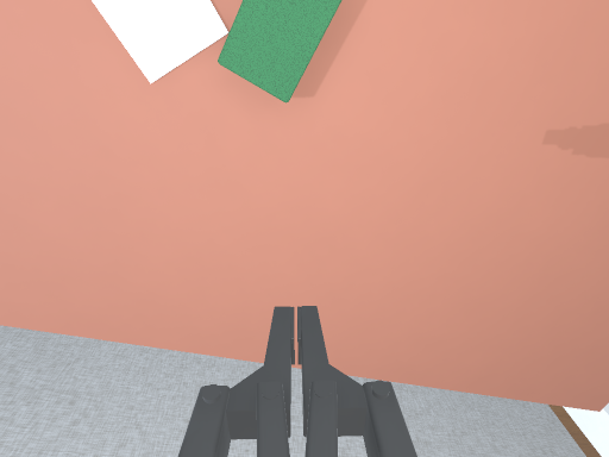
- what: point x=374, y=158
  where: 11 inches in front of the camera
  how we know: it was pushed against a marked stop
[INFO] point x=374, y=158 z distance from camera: 11 inches.
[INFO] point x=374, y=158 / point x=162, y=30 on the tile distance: 7 inches.
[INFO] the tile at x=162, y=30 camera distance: 9 inches.
